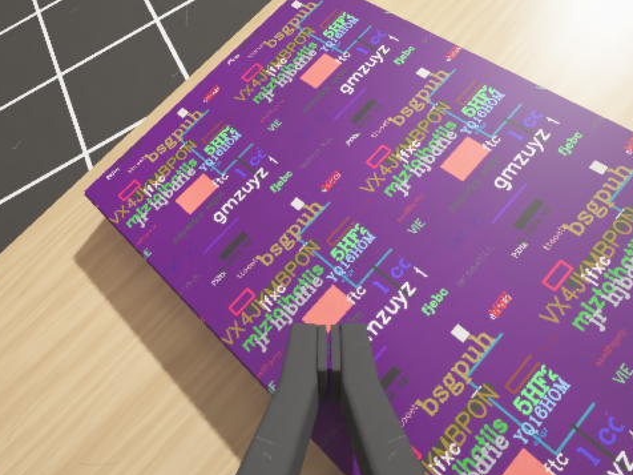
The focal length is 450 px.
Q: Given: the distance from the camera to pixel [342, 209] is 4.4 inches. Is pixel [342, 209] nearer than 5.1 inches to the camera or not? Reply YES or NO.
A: YES
